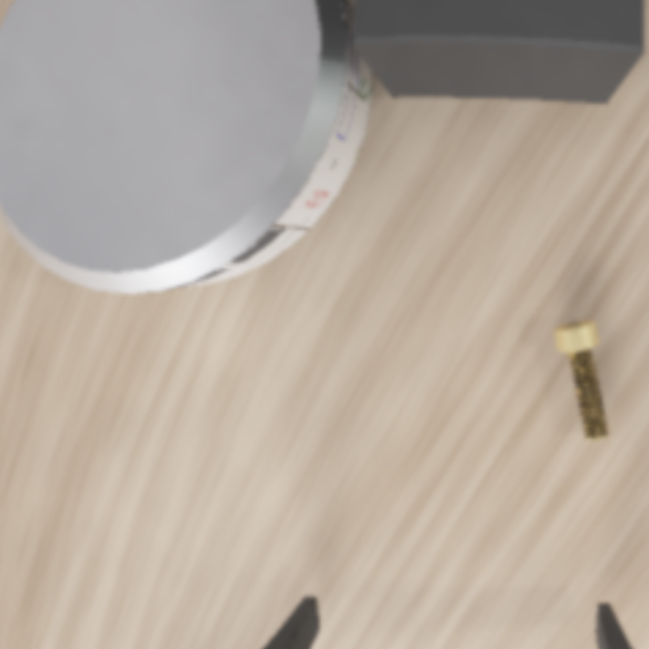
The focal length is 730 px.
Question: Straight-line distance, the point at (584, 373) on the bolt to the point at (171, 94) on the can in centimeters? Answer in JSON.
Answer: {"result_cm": 10.3}

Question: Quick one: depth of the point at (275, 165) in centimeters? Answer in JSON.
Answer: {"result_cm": 13.2}

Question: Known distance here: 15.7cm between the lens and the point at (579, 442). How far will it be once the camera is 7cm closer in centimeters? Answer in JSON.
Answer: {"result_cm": 8.7}

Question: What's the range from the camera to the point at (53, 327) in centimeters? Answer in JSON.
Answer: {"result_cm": 18.6}

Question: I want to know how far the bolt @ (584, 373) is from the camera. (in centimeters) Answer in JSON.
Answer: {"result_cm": 14.9}

